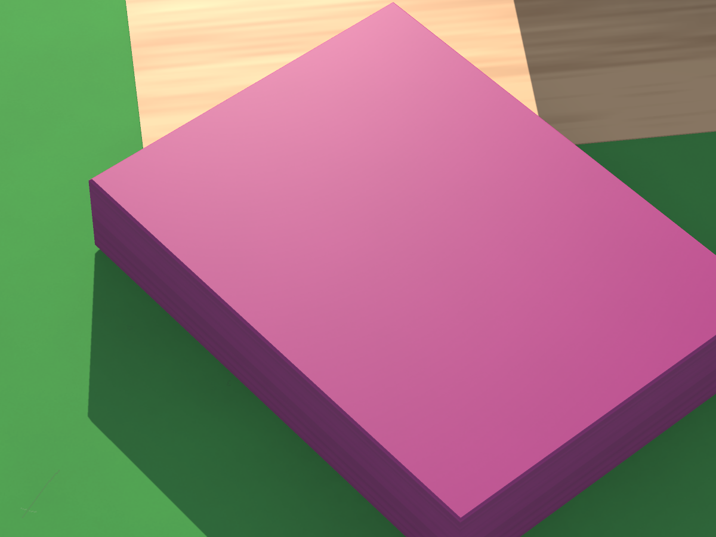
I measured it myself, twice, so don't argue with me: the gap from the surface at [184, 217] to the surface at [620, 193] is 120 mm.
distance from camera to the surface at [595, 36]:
779 mm
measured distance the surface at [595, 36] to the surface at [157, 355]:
181 mm
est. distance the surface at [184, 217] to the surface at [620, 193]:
120 mm
